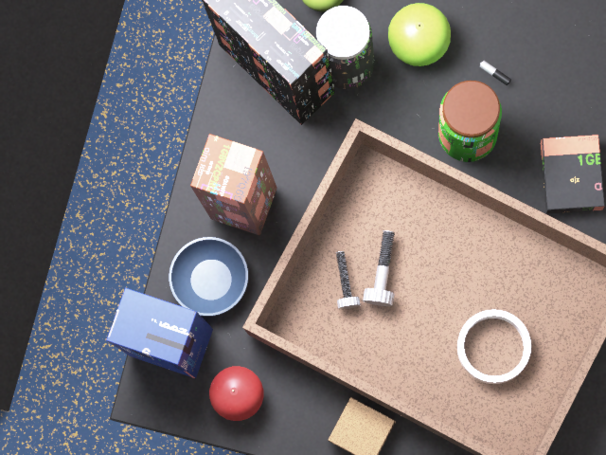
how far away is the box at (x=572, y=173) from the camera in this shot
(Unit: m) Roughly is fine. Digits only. 2.1
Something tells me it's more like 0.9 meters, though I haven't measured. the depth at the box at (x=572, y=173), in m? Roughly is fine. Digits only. 2.1
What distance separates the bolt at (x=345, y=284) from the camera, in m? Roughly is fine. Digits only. 2.1
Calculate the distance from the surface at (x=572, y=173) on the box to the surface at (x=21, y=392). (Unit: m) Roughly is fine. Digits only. 1.2
